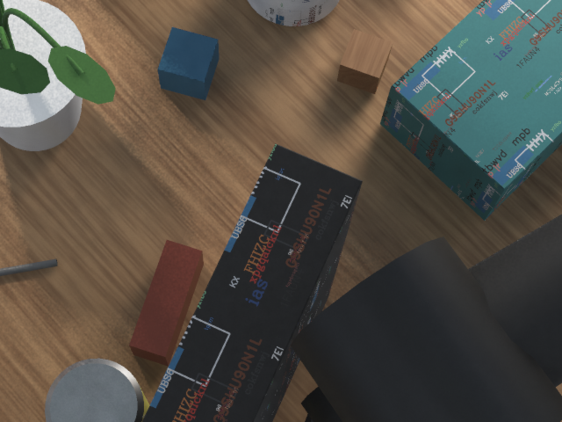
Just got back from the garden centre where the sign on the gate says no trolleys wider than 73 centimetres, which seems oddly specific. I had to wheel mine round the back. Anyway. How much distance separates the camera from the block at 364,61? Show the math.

Actual span ≈ 3.4 cm
Opposite edges: (344, 54), (384, 68)
Span in pixels = √((384 − 344)² + (68 − 54)²) = 42 px
Focal length ≈ 1220 px
Depth = focal length × actual span / span in pixels = 1220 × 3.4 / 42 = 98.8 cm
